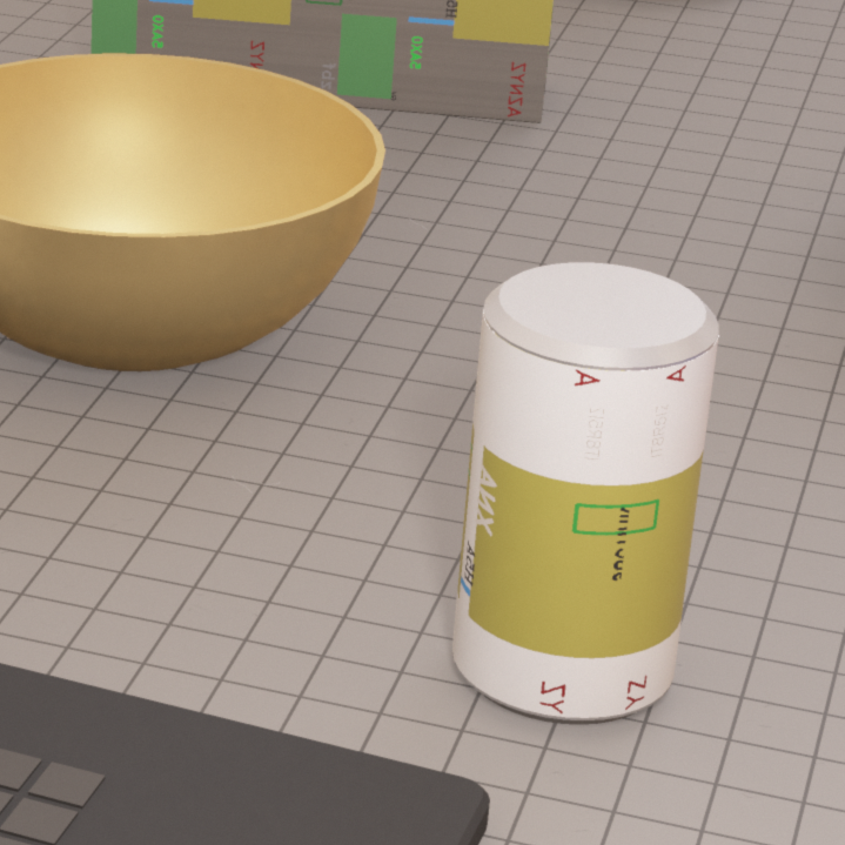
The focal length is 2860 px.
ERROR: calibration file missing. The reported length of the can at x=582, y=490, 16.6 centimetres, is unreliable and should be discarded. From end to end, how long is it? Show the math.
Depth ≈ 82.8 cm
Opposite edges: (560, 723), (606, 265)
Apparent size = √((606 − 560)² + (723 − 265)²) = 460 px
True size = depth × apparent size / focal length = 82.8 × 460 / 2860 = 13.3 cm
